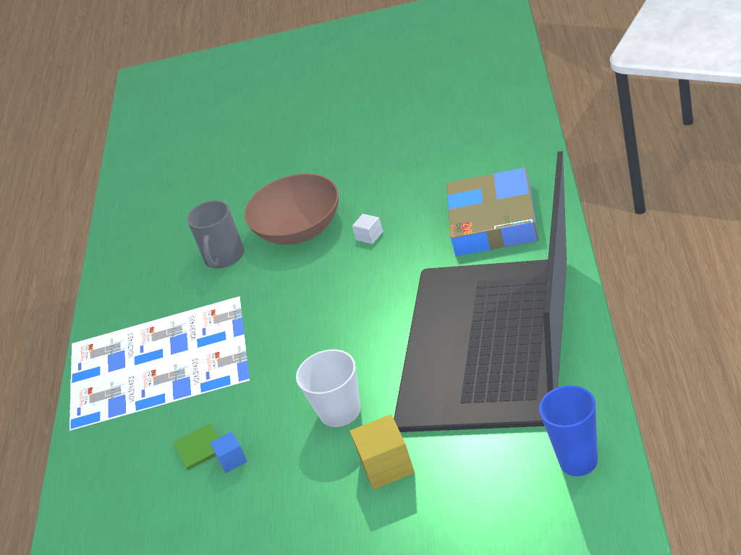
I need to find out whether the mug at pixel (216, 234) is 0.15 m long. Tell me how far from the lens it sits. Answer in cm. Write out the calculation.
Physical size ~ 11.9 cm
Edge pixels: (203, 202), (228, 265)
Apparent size = sqrt((228 - 203)**2 + (265 - 202)**2) = 68 px
Focal length ~ 1390 px
Distance from the camera = focal length * physical size / apparent size = 1390 * 11.9 / 68 = 243.2 cm
